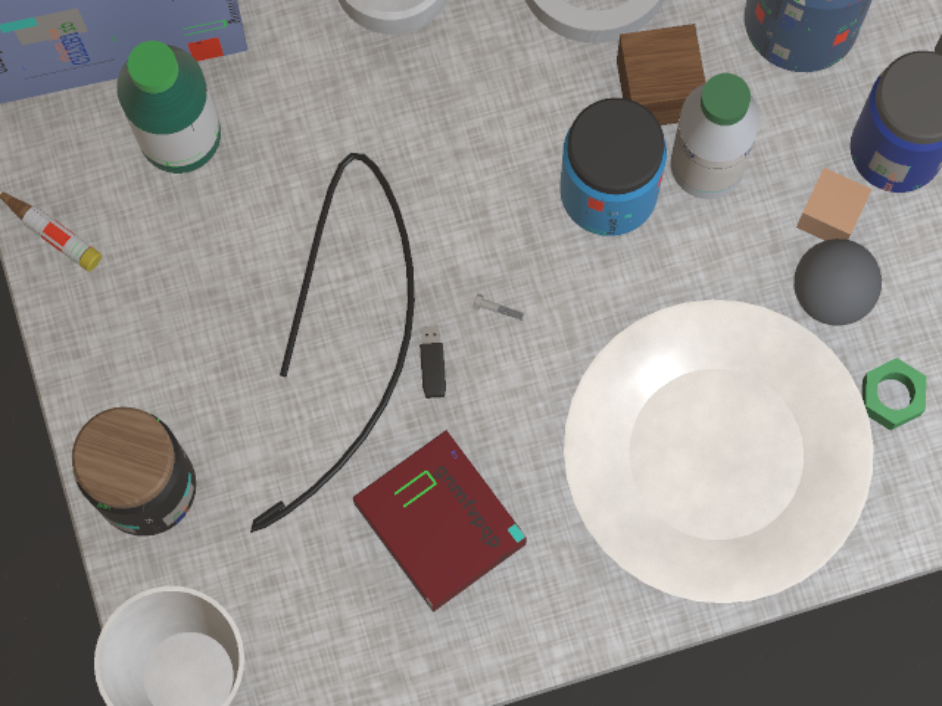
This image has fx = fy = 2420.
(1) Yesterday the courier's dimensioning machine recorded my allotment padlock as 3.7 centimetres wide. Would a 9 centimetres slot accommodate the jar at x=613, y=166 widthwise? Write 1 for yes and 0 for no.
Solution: 1
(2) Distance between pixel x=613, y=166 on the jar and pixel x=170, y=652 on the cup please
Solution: ~42 centimetres
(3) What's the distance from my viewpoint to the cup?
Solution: 155 centimetres from the camera.
